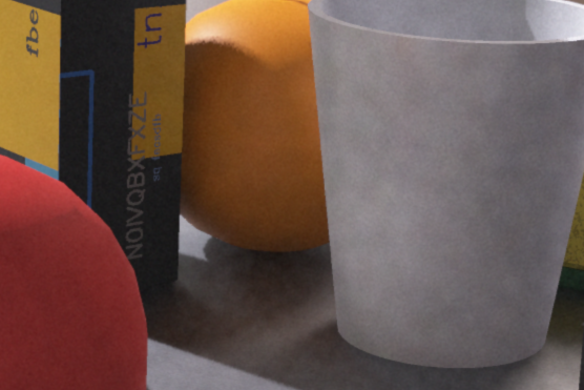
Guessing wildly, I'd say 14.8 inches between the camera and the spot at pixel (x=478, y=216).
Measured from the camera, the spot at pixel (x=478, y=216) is 18.8 inches away.
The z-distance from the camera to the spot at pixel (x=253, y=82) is 21.4 inches.
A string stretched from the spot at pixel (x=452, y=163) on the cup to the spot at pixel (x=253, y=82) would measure 3.5 inches.
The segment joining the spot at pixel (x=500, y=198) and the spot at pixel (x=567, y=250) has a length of 3.4 inches.
